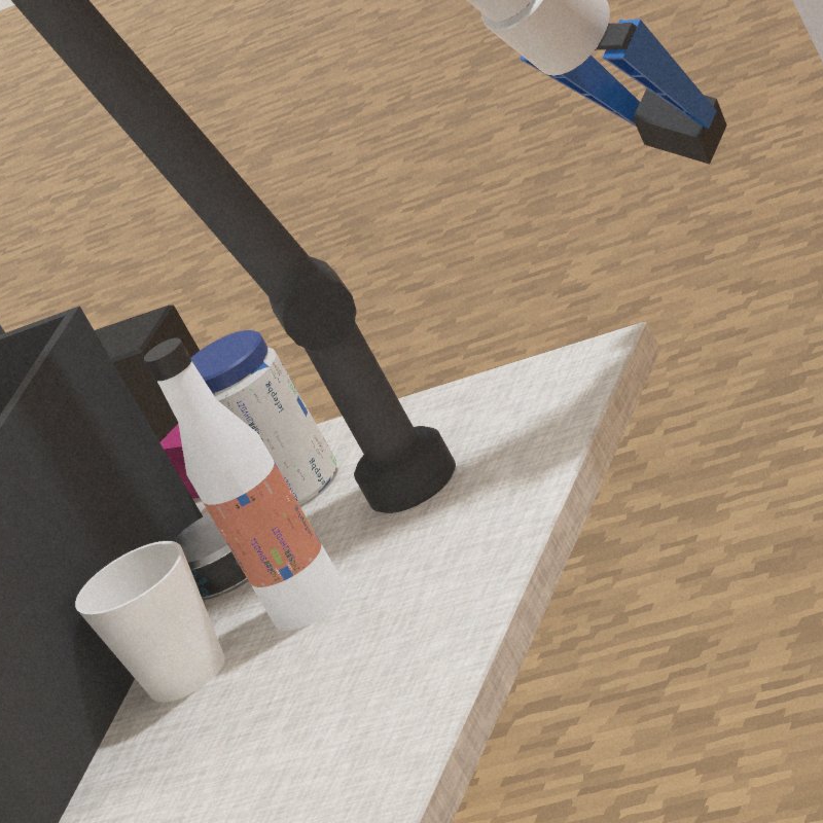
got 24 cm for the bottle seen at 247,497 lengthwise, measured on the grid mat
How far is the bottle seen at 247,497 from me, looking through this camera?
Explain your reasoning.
Real size ≈ 24.0 cm, as given
Opposite edges: (158, 344), (318, 620)
Size in pixels = √((318 − 158)² + (620 − 344)²) = 319 px
Focal length ≈ 3600 px
Distance from the camera = focal length × real size / size in pixels = 3600 × 24.0 / 319 = 270.8 cm
